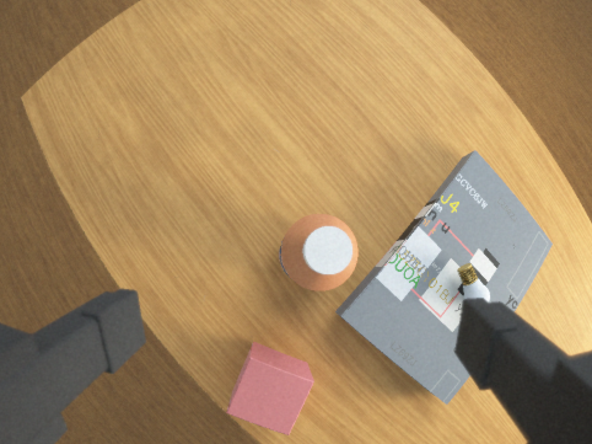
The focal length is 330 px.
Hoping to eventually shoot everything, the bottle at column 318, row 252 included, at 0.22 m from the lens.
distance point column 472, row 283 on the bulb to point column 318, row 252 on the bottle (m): 0.178
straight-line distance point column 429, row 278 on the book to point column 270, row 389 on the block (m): 0.18
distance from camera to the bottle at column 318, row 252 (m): 0.201
